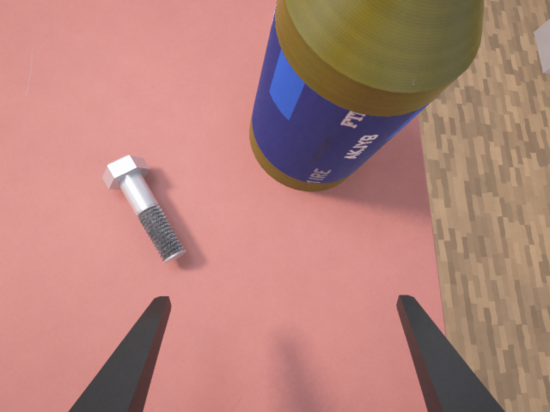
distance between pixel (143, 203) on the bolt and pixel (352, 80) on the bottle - 0.112m
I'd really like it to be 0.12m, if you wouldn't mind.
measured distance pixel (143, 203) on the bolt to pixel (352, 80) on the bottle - 0.112m
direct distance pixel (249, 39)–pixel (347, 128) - 0.126m
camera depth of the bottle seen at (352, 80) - 0.106m
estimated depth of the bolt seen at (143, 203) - 0.17m
